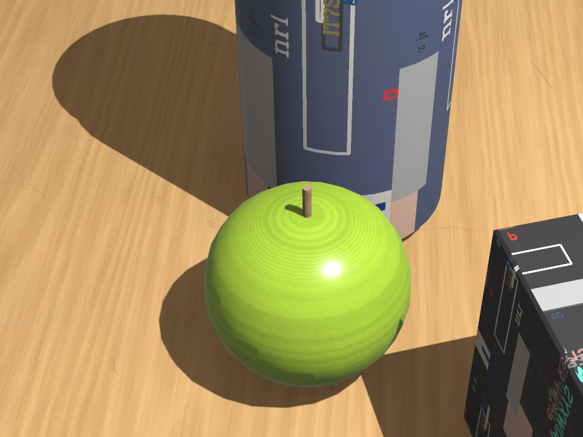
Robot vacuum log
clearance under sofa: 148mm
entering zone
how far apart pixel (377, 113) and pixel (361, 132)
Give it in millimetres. 8 mm
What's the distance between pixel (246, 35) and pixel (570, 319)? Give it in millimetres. 132 mm
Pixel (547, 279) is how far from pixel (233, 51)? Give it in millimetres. 229 mm
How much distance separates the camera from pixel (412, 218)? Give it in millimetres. 355 mm
